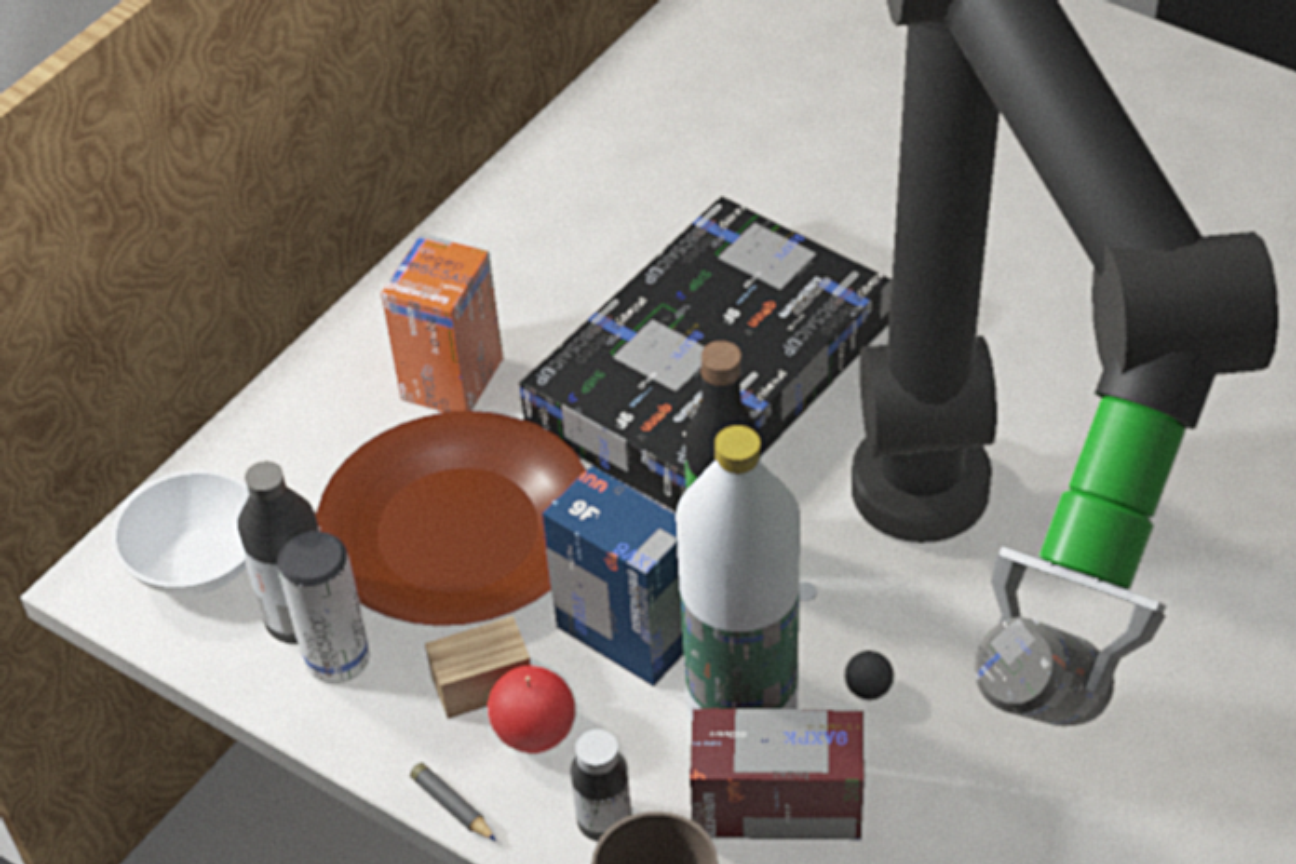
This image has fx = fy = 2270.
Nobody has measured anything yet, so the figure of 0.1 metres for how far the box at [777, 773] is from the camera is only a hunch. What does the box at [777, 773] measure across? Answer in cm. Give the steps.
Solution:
Distance ≈ 165.9 cm
Opposite edges: (689, 774), (863, 774)
Size in the image = 863 - 689 = 174 px
Physical size = distance * size in the image / focal length = 165.9 * 174 / 2270 = 12.7 cm
